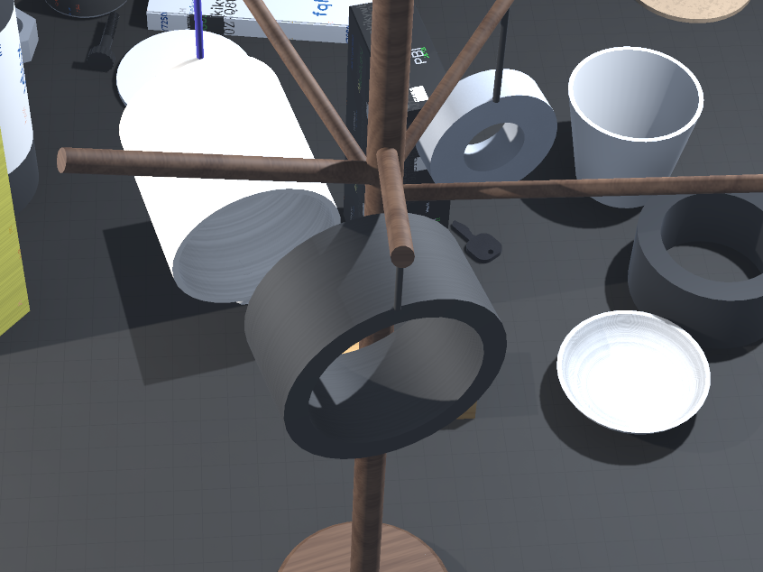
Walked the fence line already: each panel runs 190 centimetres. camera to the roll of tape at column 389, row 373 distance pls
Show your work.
Real size ≈ 9.3 cm
Endpoints: (268, 387), (478, 282)
Size in pixels = √((478 - 268)² + (387 - 282)²) = 235 px
Focal length ≈ 1930 px
Depth = focal length · real size / size in pixels = 1930 · 9.3 / 235 = 76.4 cm
